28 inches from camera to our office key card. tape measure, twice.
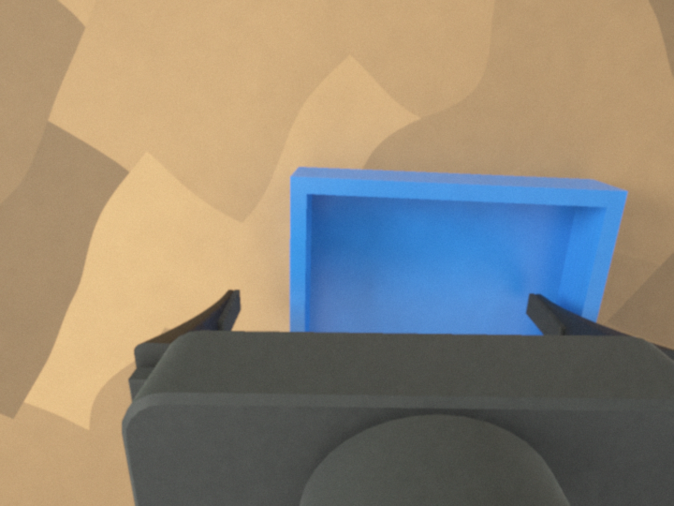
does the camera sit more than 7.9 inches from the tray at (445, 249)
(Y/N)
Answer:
N
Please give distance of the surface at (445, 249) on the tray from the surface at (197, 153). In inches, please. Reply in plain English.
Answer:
approx 3.8 inches
